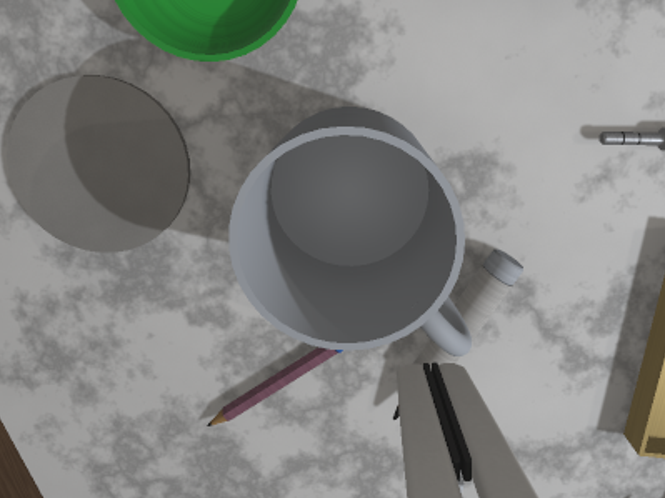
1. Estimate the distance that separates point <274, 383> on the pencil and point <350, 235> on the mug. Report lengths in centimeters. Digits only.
9.2
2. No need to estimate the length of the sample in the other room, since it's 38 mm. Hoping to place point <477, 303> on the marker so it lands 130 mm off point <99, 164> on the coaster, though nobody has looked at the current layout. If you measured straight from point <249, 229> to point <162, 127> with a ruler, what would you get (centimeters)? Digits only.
8.2
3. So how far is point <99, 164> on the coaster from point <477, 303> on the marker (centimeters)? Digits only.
20.2
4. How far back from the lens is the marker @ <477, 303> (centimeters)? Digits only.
25.8
